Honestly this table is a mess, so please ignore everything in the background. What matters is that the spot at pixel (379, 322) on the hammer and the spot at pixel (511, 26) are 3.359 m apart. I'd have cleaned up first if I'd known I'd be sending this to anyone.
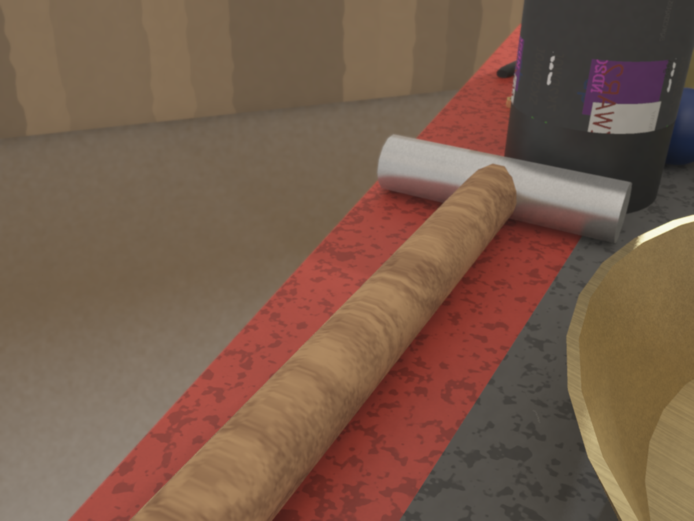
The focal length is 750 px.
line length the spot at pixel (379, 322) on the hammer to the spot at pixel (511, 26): 3.359 m
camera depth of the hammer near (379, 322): 0.211 m
